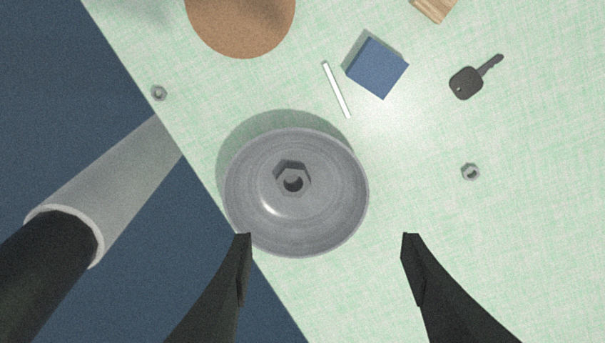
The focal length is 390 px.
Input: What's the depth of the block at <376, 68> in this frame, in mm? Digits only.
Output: 356
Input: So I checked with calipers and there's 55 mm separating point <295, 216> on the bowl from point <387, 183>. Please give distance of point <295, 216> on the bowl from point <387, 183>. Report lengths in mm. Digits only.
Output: 55
